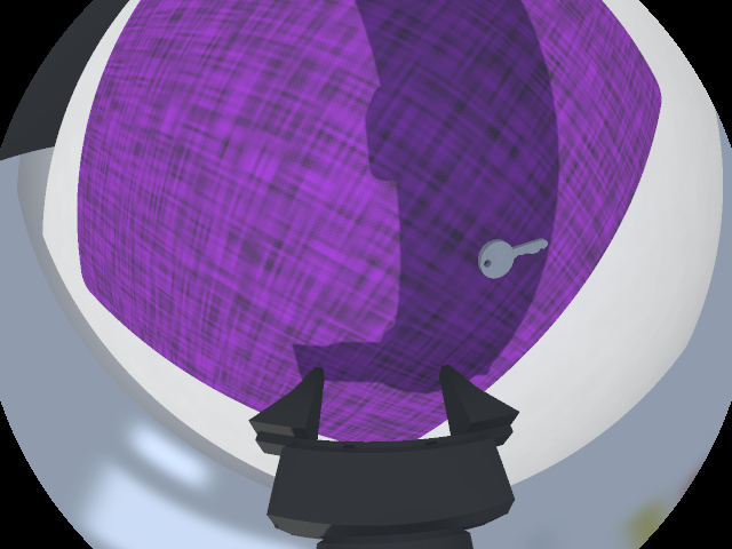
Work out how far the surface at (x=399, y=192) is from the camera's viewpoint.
10 centimetres.
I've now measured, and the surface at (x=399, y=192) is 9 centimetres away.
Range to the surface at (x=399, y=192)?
9 centimetres.
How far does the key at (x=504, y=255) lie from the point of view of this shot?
10 centimetres.
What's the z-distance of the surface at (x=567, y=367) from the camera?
14 centimetres.
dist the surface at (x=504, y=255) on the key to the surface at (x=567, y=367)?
14 centimetres.
